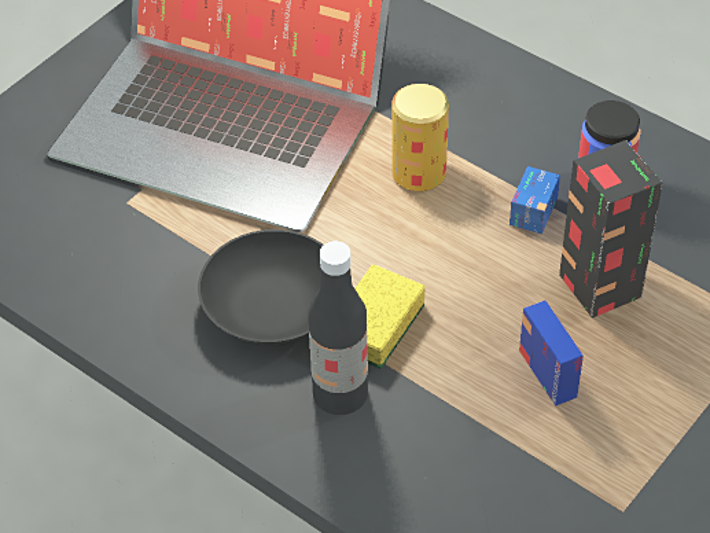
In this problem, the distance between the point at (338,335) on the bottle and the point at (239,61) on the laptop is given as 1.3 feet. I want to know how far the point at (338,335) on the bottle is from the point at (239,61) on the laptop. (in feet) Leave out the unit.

1.3

